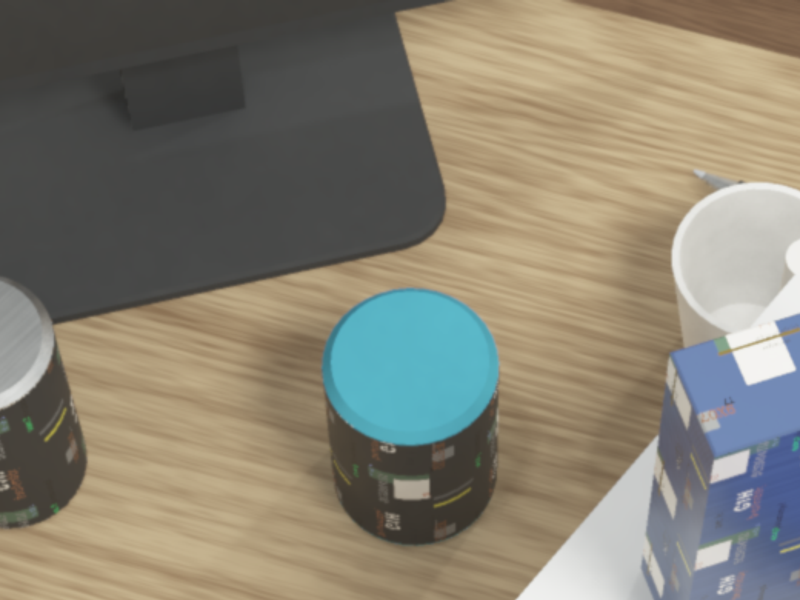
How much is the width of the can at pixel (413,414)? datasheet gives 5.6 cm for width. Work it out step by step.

Real size ≈ 5.6 cm (your figure)
So the width is 5.6 cm.
